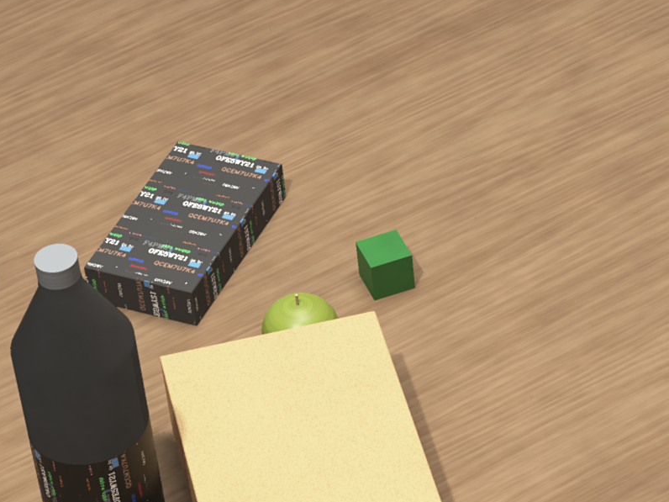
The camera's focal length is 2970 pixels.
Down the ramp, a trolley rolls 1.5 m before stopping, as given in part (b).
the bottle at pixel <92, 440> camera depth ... 2.1 m
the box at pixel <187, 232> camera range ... 2.48 m
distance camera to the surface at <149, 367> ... 2.41 m
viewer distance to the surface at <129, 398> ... 2.1 m
